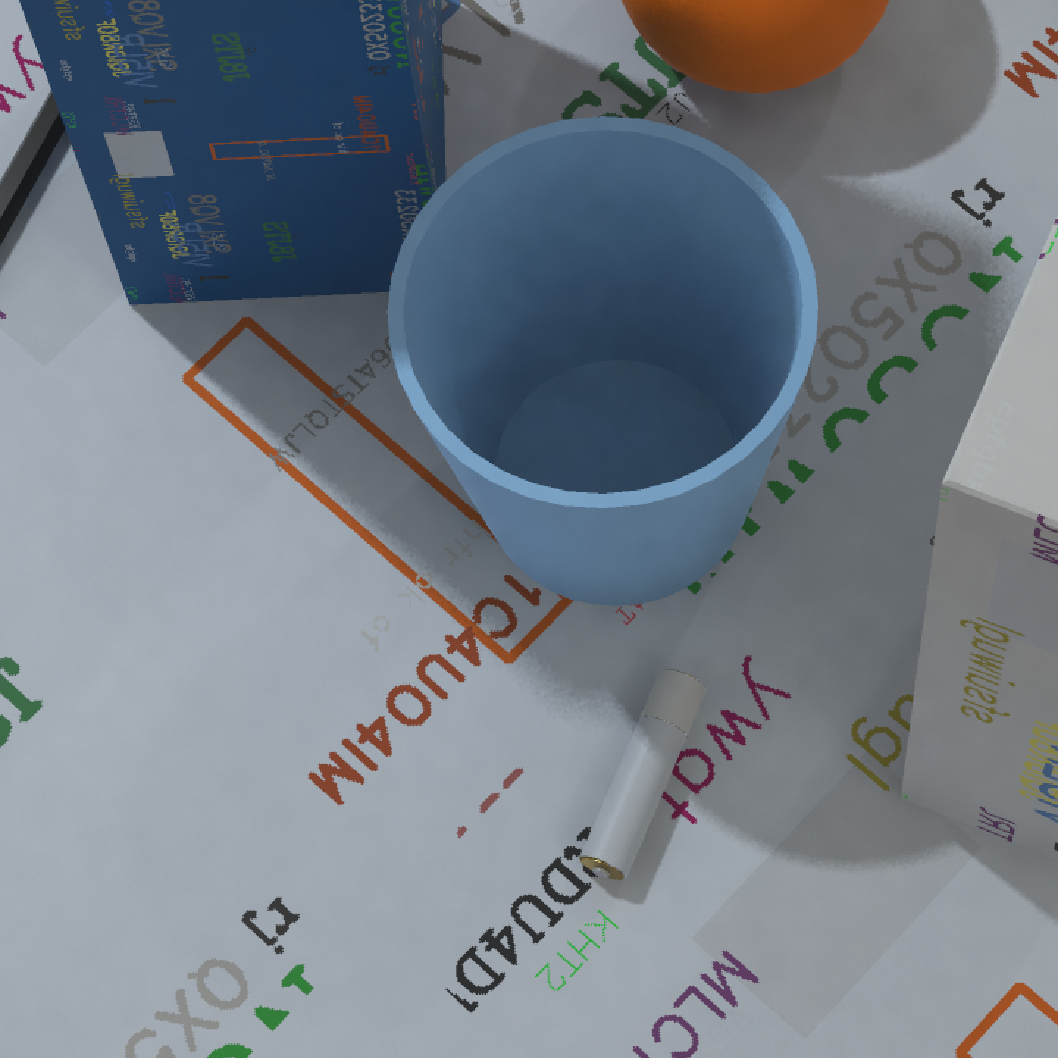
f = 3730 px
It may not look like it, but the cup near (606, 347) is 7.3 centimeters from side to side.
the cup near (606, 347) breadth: 7.3 centimeters
